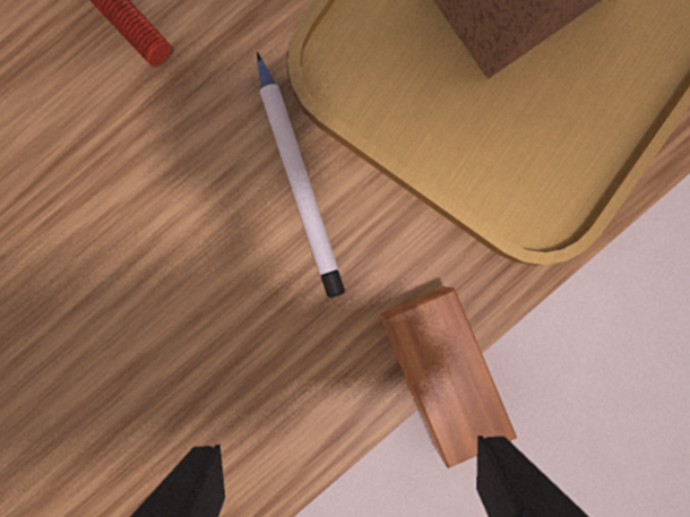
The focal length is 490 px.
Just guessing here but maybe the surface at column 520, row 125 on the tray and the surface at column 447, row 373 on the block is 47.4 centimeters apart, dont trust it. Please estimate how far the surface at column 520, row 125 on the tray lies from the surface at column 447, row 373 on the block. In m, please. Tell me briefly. Around 0.108 metres.
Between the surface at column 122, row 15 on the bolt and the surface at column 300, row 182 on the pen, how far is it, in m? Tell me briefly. About 0.092 metres.
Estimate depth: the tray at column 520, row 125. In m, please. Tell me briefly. That's 0.207 metres.
